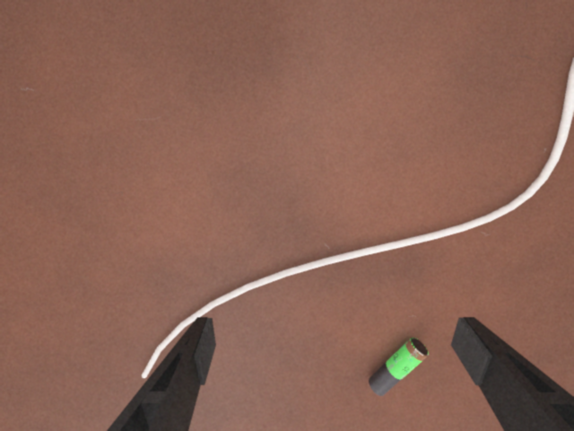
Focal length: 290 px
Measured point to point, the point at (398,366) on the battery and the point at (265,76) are 0.202 m apart.
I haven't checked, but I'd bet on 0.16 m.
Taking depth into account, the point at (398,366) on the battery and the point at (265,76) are 0.202 m apart.
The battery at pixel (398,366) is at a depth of 0.204 m.
